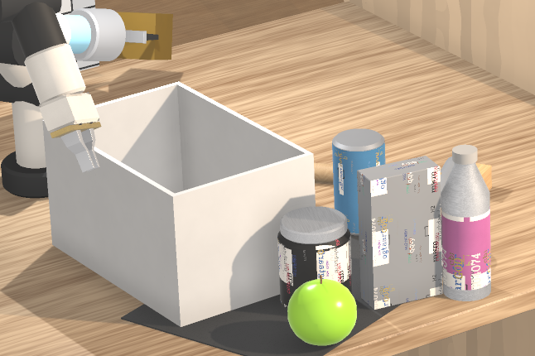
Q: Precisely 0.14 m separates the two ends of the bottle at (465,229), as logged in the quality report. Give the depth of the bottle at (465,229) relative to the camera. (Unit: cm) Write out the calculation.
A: Physical size ~ 14.0 cm (given)
Edges: (464, 145), (467, 300)
Size in the image = sqrt((467 - 464)**2 + (300 - 145)**2) = 155 px
Focal length ~ 3170 px
Distance from the camera = focal length * physical size / size in the image = 3170 * 14.0 / 155 = 286.3 cm
